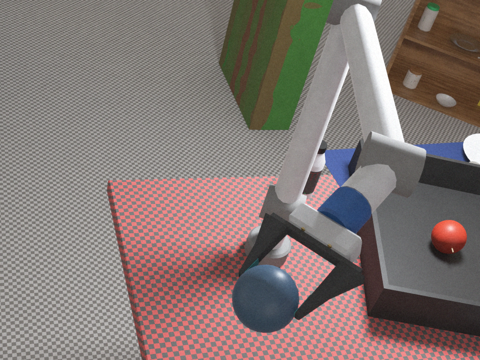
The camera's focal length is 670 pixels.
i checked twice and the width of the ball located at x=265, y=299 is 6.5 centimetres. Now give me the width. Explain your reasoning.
Real span = 6.5 cm (as stated)
There's nothing to calculate: the width is 6.5 cm.
